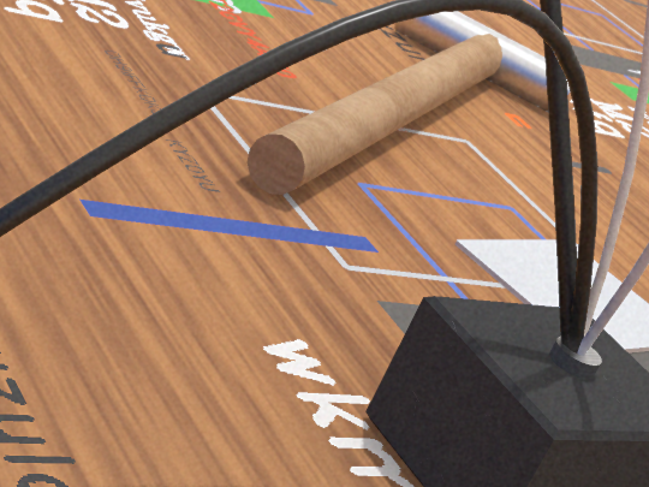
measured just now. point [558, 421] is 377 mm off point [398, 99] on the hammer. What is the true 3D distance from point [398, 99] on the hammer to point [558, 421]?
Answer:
377 mm
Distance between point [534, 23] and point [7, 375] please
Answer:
212 mm
